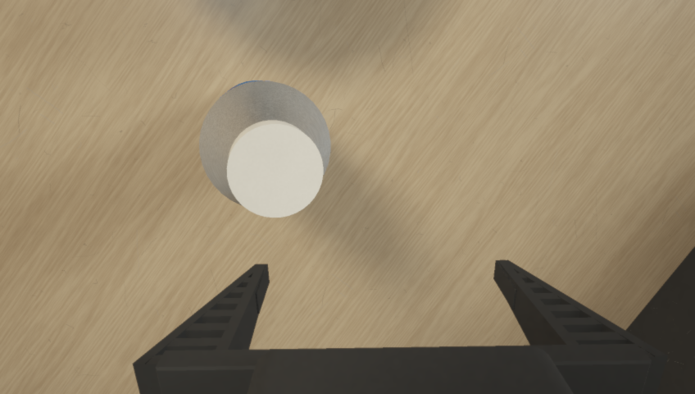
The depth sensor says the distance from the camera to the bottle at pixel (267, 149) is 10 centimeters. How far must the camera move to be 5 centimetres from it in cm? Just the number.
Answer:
5
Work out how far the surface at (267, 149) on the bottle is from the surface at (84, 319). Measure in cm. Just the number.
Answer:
19
